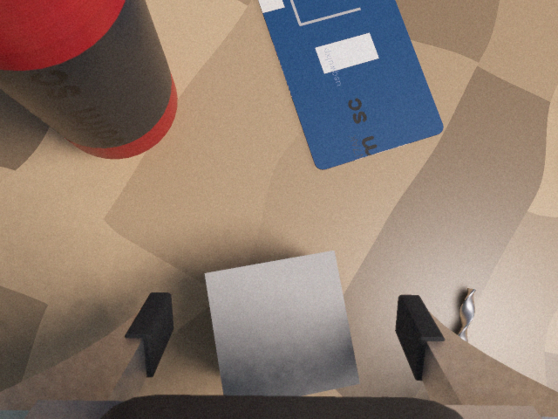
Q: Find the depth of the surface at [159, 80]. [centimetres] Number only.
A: 13.9
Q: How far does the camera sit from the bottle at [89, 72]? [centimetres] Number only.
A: 10.4
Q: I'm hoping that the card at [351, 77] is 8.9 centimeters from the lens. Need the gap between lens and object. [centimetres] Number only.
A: 17.8
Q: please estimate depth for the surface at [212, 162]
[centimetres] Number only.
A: 17
